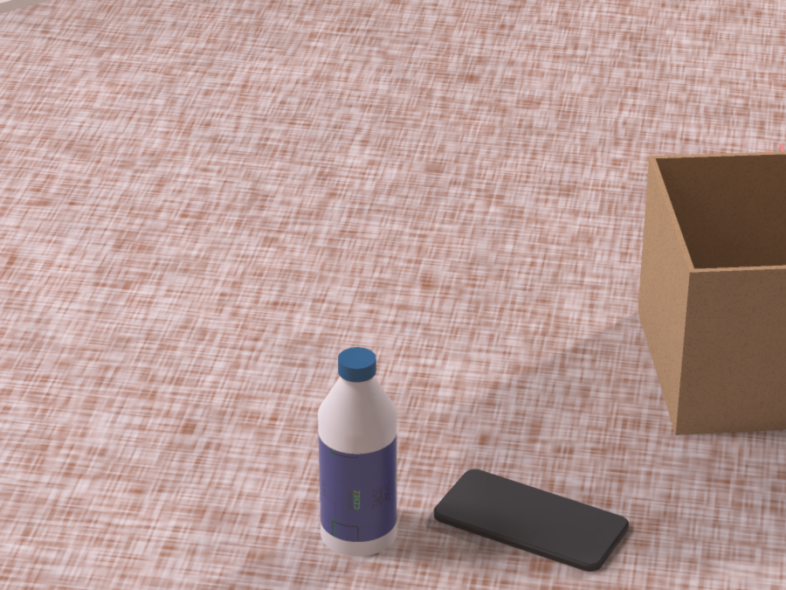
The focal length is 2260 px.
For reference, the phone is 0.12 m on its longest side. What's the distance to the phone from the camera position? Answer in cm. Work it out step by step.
True size ≈ 12.0 cm (your figure)
Endpoints: (448, 491), (615, 547)
Size in pixels = √((615 - 448)² + (547 - 491)²) = 176 px
Distance = focal length × true size / size in pixels = 2260 × 12.0 / 176 = 154.1 cm
